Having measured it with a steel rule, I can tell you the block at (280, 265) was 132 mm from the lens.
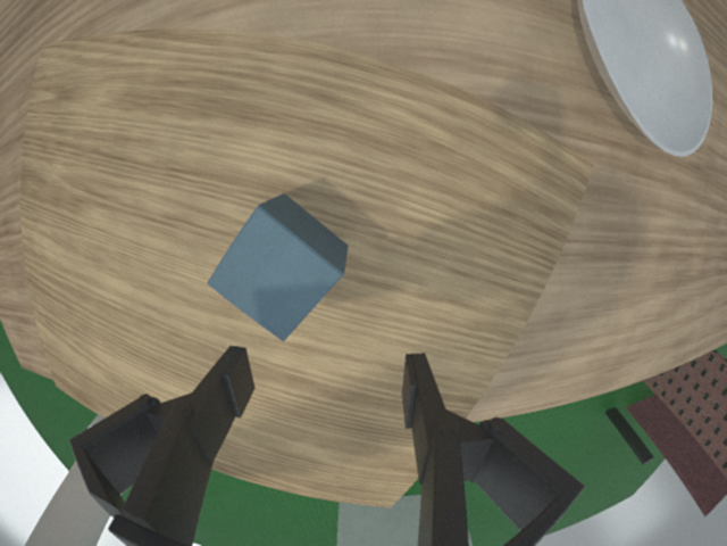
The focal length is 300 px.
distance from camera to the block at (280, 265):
132 mm
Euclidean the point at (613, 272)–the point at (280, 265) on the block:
248 mm
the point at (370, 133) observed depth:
156 mm
